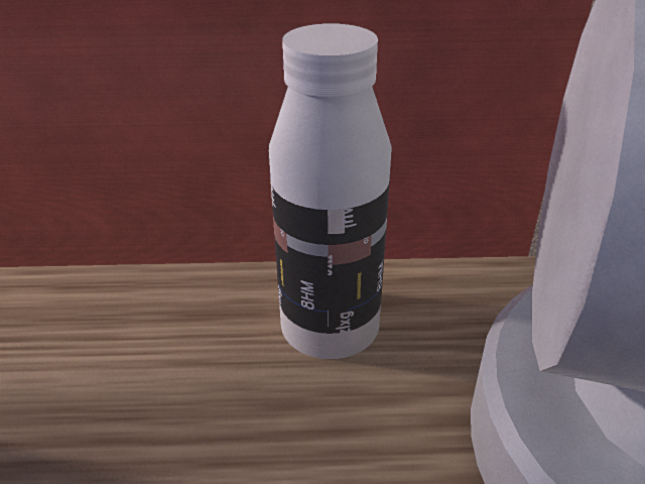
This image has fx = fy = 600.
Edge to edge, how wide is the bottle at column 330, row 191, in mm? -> 41 millimetres
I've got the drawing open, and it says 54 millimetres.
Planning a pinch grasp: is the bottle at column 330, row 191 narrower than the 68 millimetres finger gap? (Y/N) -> Y
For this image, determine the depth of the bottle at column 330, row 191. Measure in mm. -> 260 millimetres
